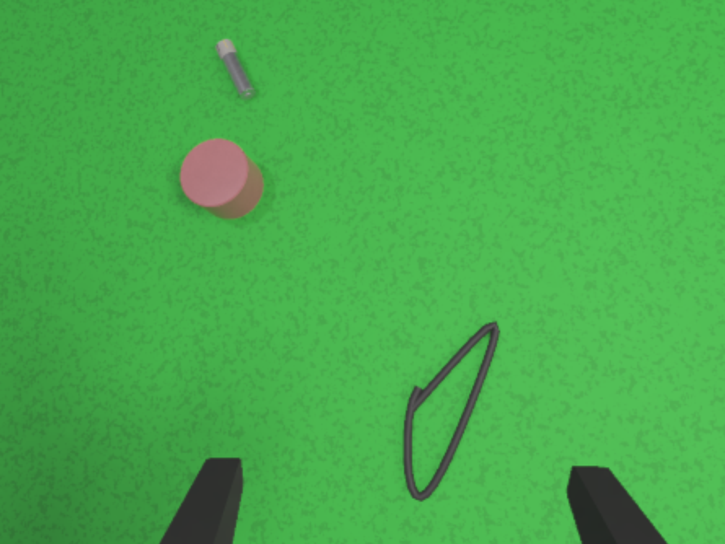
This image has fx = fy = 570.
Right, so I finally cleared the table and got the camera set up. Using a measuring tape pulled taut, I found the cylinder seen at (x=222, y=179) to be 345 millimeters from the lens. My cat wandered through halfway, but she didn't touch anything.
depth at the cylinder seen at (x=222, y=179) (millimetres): 345
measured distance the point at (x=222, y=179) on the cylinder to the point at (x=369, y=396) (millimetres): 156
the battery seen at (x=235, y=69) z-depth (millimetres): 378
